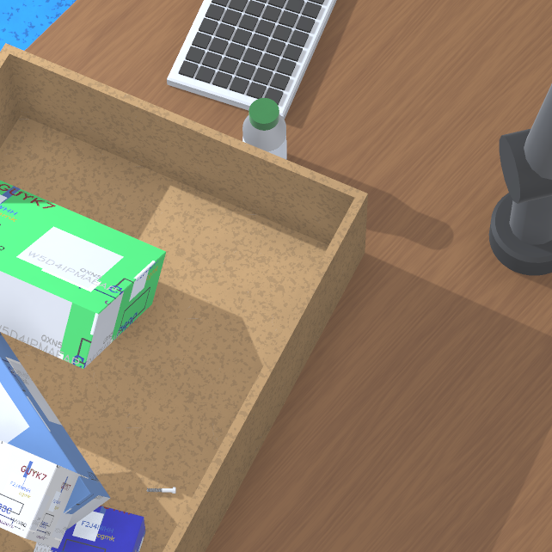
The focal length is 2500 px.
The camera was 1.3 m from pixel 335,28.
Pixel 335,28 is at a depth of 1.3 m.
